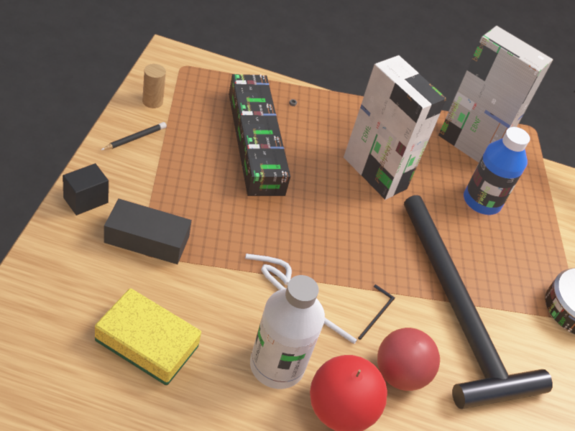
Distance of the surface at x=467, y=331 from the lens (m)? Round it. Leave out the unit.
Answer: 0.92
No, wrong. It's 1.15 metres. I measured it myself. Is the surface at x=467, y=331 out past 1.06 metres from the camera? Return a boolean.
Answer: true
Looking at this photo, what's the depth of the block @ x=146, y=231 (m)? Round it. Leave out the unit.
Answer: 1.14
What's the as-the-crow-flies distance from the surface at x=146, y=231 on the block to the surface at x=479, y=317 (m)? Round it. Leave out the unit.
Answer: 0.49
